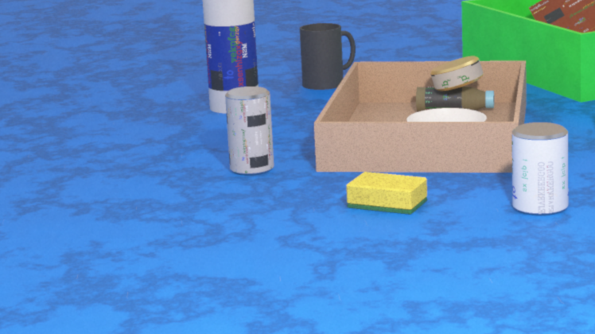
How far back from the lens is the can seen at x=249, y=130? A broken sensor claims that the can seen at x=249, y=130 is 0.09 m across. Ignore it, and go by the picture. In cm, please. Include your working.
Physical size ≈ 6.4 cm
Edges: (228, 132), (271, 129)
Size in pixels = √((271 - 228)² + (132 - 129)²) = 43 px
Focal length ≈ 1360 px
Distance from the camera = focal length · physical size / size in pixels = 1360 · 6.4 / 43 = 202.4 cm
